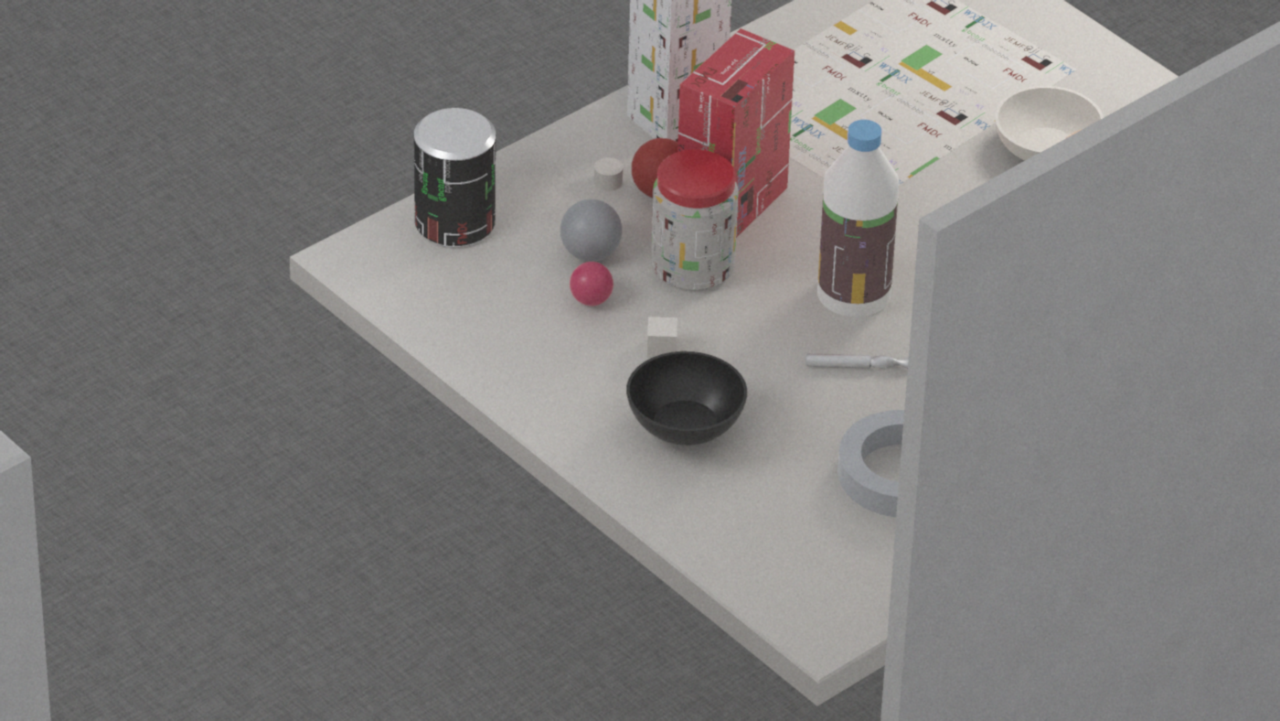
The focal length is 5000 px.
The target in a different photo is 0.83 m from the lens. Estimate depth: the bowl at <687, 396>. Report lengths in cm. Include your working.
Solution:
True span ≈ 10.4 cm
Opposite edges: (627, 398), (746, 398)
Span in pixels = 746 - 627 = 119 px
Depth = focal length × true span / span in pixels = 5000 × 10.4 / 119 = 437.0 cm
